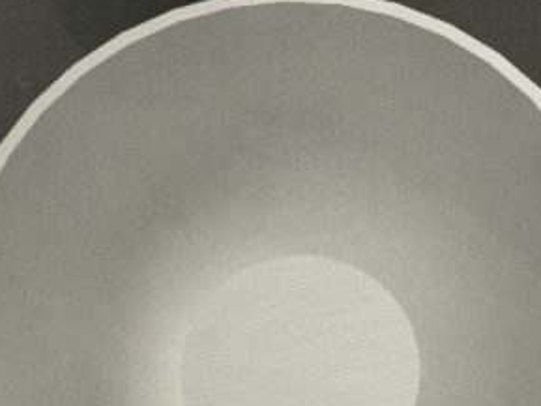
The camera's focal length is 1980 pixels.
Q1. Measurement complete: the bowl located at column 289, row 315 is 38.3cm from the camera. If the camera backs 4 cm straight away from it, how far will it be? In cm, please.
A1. That comes to 42.3 cm.

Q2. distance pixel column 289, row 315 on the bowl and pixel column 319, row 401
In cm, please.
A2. As the crow flies, pixel column 289, row 315 on the bowl to pixel column 319, row 401 is 1.8 cm.

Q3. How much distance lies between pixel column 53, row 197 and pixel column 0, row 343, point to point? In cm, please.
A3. The 3D distance between pixel column 53, row 197 and pixel column 0, row 343 comes to 2.9 cm.

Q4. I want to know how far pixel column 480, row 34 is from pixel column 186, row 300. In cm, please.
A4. Measured point to point, pixel column 480, row 34 and pixel column 186, row 300 are 8.2 cm apart.

